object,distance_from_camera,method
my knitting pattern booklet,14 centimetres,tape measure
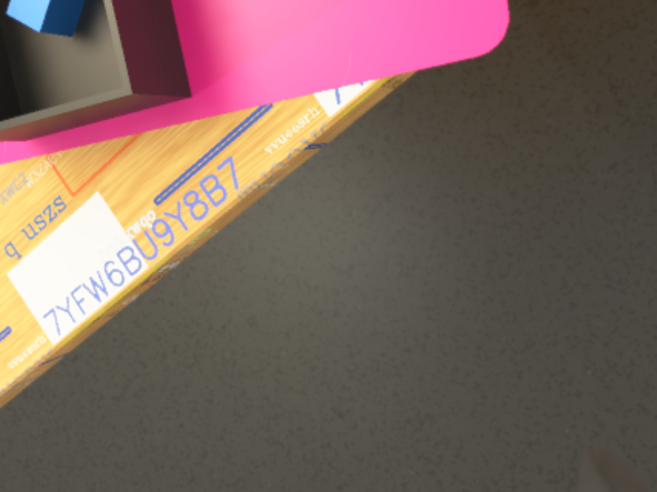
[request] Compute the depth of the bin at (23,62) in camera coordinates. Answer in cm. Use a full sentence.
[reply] The bin at (23,62) has a depth from the camera of 42.3 centimeters.
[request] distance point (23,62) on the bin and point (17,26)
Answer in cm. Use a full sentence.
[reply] The vector from point (23,62) on the bin to point (17,26) has a length of 1.8 centimeters.
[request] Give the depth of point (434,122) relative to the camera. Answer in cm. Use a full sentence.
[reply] The range from the camera to point (434,122) is 107.7 centimeters.
